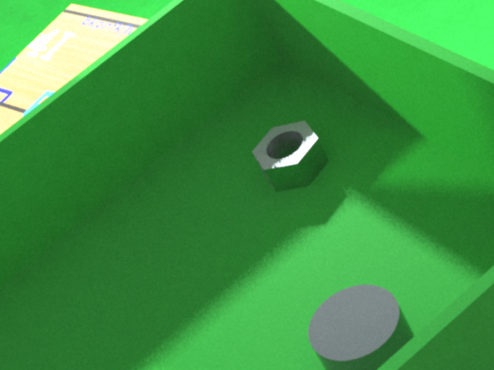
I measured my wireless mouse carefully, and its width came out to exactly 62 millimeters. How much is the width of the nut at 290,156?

32 millimeters

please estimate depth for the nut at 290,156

669 millimeters

